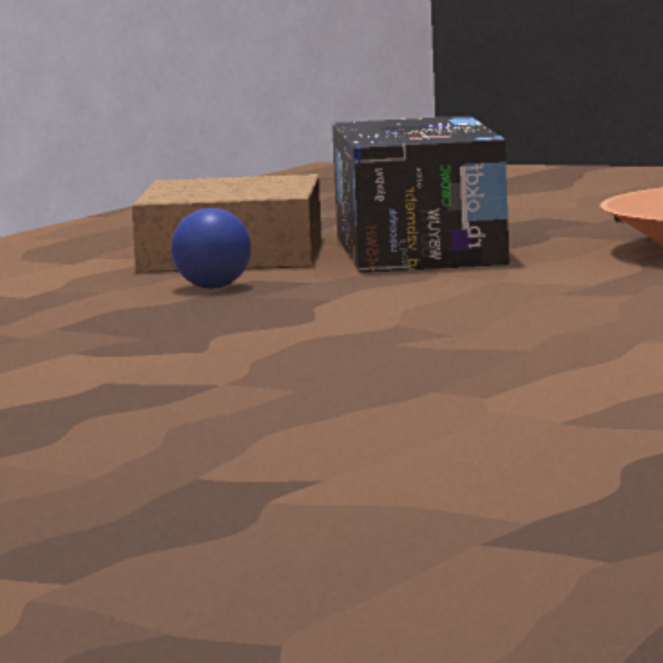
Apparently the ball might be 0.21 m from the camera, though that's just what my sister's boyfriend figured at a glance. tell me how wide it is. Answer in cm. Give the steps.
Distance from the camera ~ 130.2 cm
Edge pixels: (183, 220), (239, 276)
Apparent size = sqrt((239 - 183)**2 + (276 - 220)**2) = 79 px
Focal length ~ 2650 px
True size = distance from the camera * apparent size / focal length = 130.2 * 79 / 2650 = 3.9 cm
